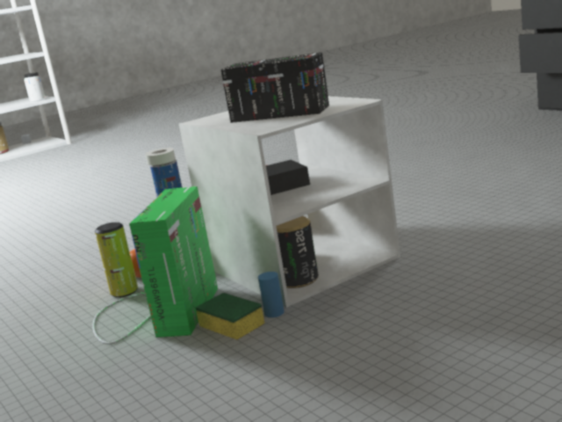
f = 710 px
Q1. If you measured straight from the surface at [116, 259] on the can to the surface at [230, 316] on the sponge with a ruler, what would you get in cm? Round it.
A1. 31

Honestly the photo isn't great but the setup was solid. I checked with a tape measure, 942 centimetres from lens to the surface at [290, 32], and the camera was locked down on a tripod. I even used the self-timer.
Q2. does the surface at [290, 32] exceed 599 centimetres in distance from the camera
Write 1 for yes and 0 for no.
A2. 1

